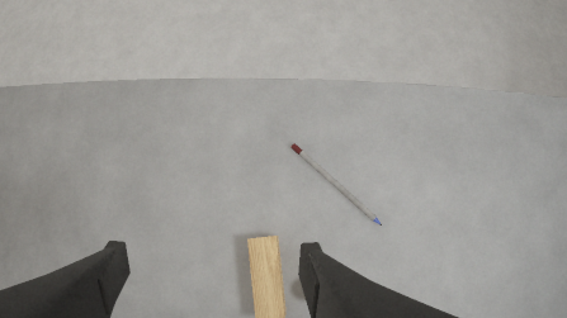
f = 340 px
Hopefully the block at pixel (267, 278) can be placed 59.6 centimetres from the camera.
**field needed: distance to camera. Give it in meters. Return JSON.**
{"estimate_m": 0.342}

